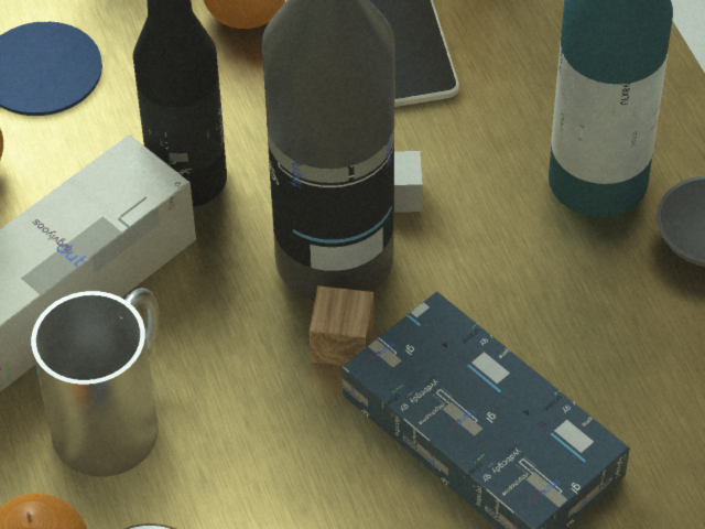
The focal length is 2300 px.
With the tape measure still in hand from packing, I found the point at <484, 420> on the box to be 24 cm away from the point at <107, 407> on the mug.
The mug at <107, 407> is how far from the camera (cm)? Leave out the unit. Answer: 143
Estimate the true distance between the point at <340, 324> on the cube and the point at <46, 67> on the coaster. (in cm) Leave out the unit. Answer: 34
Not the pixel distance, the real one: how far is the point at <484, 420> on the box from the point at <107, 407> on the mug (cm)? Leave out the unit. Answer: 24
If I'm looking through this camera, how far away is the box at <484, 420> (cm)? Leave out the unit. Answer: 147
